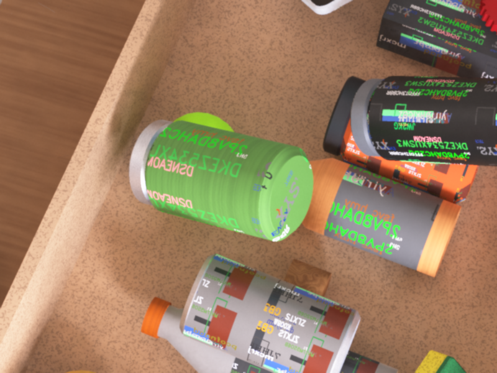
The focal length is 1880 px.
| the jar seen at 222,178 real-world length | 0.14 meters. |
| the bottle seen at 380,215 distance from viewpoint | 1.47 meters. |
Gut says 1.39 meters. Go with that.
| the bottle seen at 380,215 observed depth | 1.47 meters. |
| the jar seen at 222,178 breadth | 0.07 meters. |
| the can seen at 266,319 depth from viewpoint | 1.37 meters. |
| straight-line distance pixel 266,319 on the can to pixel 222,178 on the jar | 0.11 meters. |
